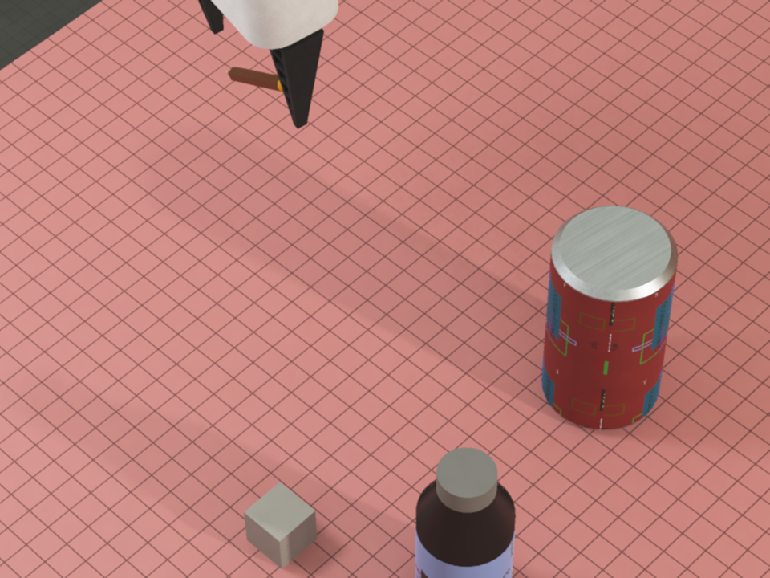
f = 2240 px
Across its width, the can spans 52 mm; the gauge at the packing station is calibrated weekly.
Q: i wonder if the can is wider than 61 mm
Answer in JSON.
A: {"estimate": false}
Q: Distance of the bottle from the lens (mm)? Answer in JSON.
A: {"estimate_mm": 884}
